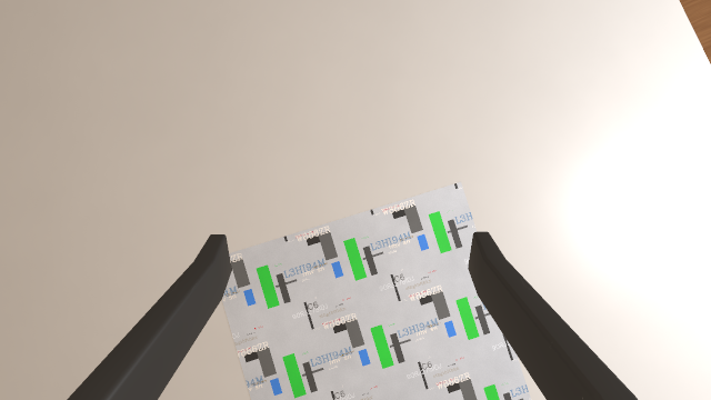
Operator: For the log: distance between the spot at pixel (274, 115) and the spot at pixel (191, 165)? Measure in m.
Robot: Roughly 0.077 metres.
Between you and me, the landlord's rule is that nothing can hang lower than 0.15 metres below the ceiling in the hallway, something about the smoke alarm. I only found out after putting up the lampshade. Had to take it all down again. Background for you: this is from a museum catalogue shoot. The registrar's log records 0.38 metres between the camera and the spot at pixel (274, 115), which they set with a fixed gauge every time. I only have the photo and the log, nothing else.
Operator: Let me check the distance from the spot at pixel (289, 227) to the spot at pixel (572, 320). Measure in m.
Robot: It comes to 0.242 metres.
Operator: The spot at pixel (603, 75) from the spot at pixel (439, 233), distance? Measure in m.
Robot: 0.195 metres
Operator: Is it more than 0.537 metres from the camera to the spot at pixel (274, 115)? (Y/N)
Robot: N
